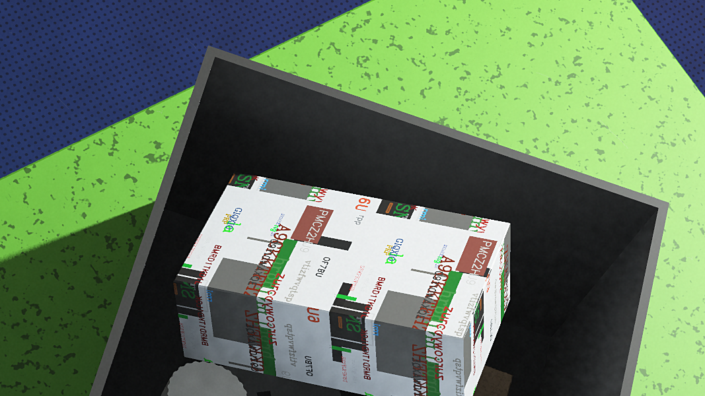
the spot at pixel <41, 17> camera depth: 2.44m
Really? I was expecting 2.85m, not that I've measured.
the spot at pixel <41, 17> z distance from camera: 2.44m
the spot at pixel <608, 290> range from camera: 1.34m
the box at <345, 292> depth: 1.21m
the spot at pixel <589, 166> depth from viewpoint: 1.54m
